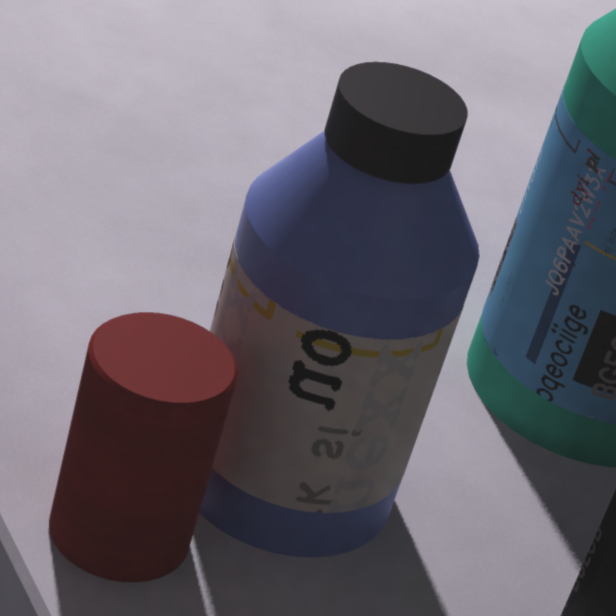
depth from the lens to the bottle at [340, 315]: 46.8 cm.
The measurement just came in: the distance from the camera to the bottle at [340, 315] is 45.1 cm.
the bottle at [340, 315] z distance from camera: 45.1 cm.
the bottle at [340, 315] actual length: 11.8 cm.
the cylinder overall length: 6.1 cm.
